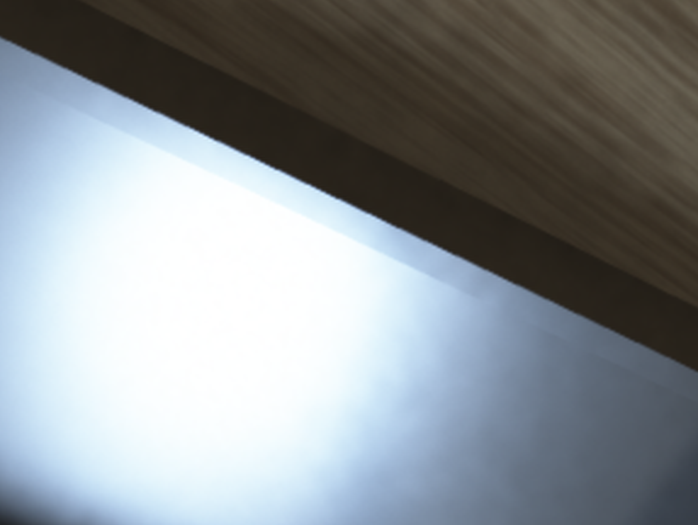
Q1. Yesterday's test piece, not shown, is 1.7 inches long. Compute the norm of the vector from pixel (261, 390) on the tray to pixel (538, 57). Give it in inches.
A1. I'd say 4.9 inches.

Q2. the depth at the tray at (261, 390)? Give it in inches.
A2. The depth is 10.4 inches.

